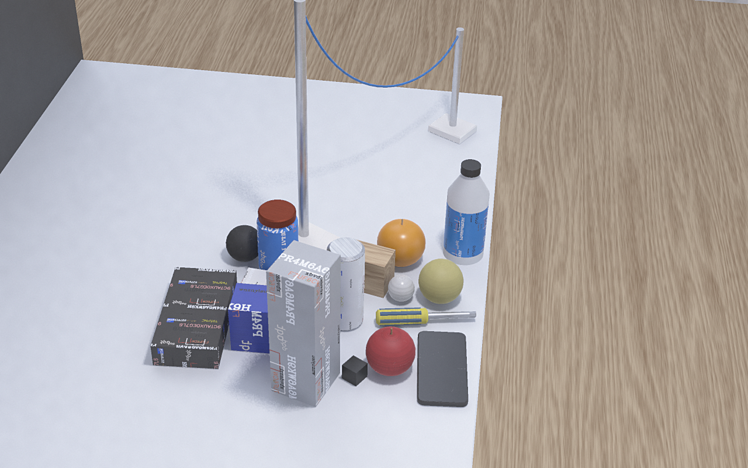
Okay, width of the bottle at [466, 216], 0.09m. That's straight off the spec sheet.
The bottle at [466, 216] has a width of 0.09m.
